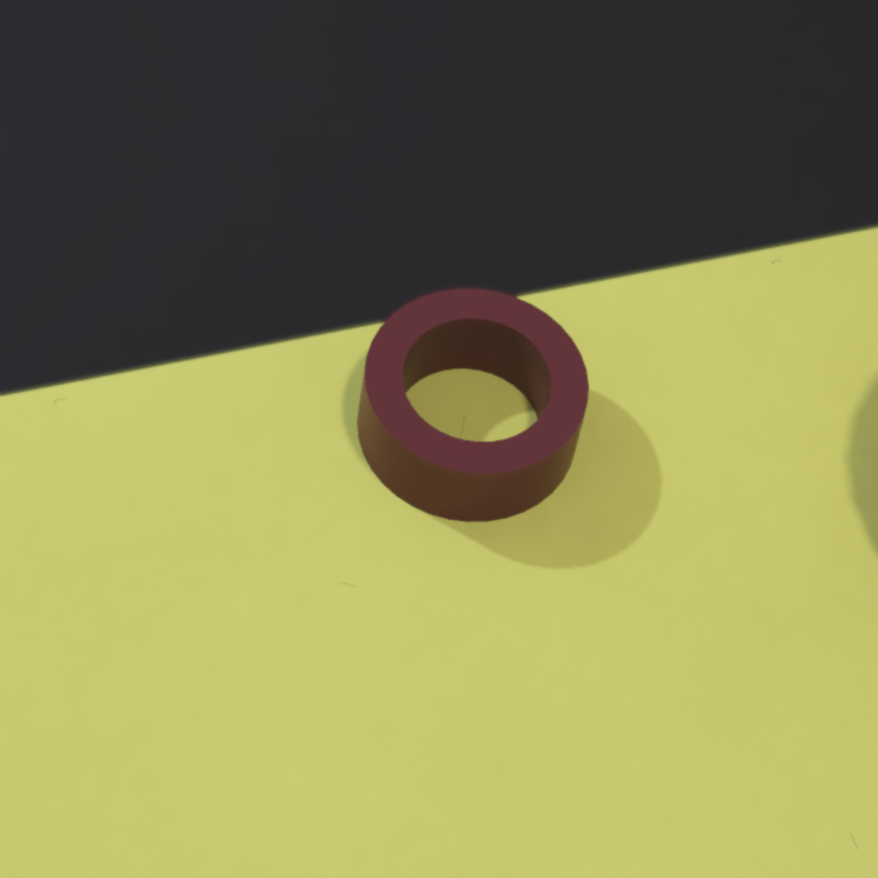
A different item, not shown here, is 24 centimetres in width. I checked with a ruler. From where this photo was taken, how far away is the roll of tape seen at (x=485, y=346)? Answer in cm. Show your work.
True span ≈ 4.7 cm
Opposite edges: (362, 389), (582, 421)
Apparent span = √((582 - 362)² + (421 - 389)²) = 222 px
Focal length ≈ 3070 px
Depth = focal length × true span / apparent span = 3070 × 4.7 / 222 = 65.0 cm
